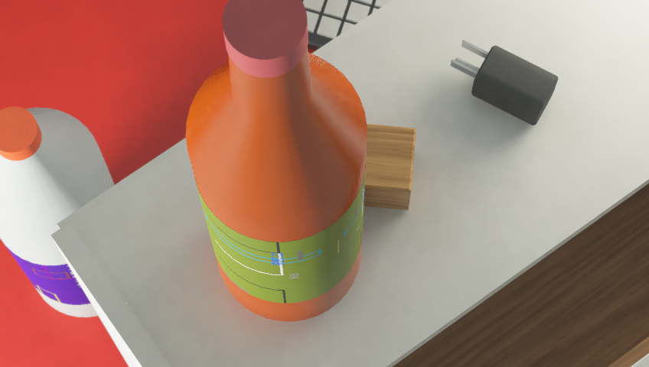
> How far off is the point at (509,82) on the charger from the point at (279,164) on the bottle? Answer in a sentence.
Between the point at (279,164) on the bottle and the point at (509,82) on the charger, the distance is 245 mm.
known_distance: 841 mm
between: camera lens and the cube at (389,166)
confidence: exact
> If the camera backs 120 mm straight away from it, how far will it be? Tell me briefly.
That would be 961 mm.
